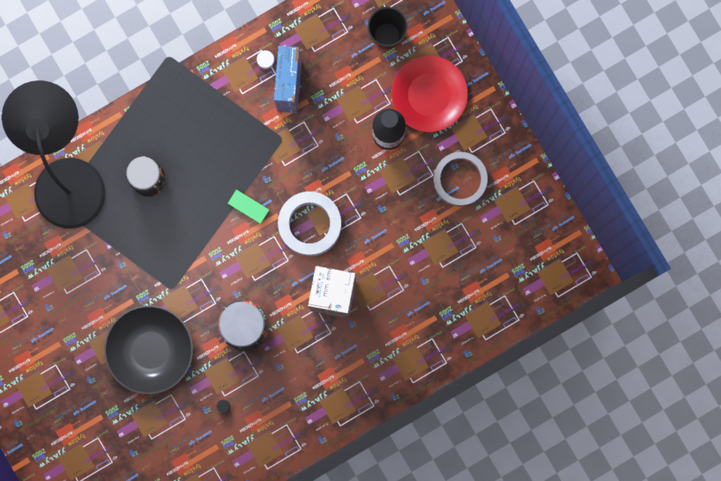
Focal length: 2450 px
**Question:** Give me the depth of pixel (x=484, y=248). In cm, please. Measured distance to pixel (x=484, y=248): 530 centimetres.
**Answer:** 530 centimetres

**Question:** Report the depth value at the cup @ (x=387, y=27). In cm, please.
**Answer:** approximately 533 centimetres

